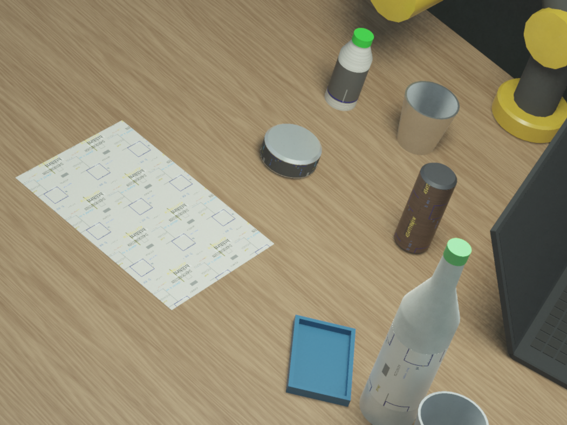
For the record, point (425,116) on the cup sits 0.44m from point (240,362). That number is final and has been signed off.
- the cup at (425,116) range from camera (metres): 2.38
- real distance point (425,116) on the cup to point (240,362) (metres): 0.44
